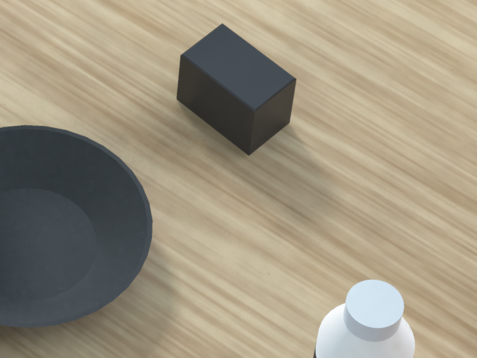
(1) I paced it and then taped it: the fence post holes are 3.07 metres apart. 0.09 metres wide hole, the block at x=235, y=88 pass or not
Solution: Yep
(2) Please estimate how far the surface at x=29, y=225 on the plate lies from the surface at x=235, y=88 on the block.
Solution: I get 0.15 metres.
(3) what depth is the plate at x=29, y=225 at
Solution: Depth: 1.32 metres.
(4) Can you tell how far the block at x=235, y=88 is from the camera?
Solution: Somewhere near 1.34 metres.
